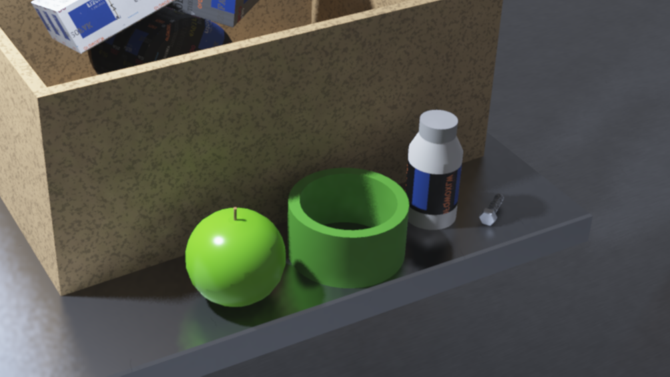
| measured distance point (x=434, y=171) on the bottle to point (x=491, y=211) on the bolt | 6.9 cm |
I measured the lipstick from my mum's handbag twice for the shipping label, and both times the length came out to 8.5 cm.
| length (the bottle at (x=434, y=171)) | 9.9 cm |
